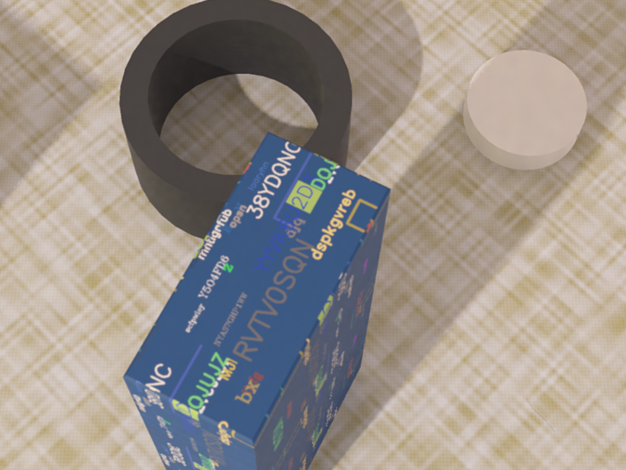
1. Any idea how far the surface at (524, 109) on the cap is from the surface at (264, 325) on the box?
Around 261 mm
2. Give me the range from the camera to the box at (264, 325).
Around 347 mm
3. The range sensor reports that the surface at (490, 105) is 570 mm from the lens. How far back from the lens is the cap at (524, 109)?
Around 569 mm
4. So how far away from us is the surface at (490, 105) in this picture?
570 mm
